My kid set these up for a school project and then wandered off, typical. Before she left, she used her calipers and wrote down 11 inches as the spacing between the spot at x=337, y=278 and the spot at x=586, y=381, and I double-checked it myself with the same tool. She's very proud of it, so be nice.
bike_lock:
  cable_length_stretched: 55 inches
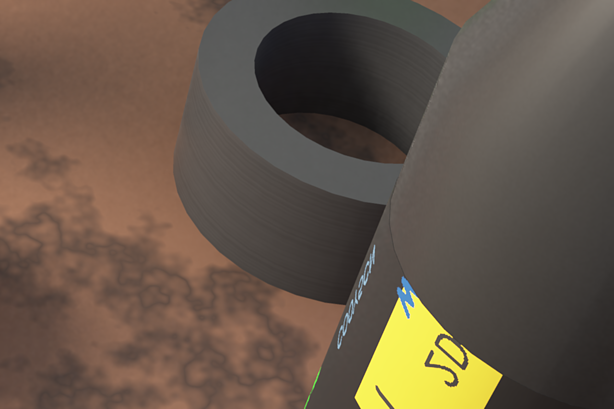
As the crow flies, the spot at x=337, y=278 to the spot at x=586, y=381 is 11 inches.
